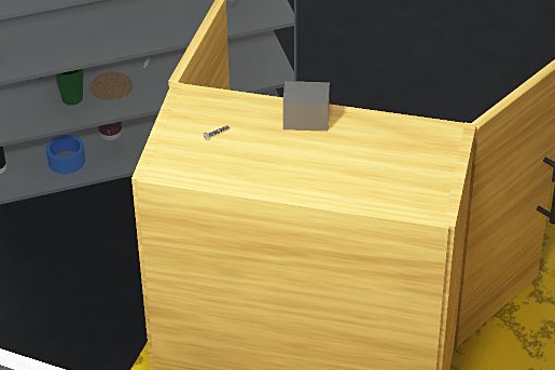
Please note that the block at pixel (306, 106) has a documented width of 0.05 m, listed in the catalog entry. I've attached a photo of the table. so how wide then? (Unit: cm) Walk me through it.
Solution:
Real span = 5.0 cm (as stated)
Answer: 5.0 cm
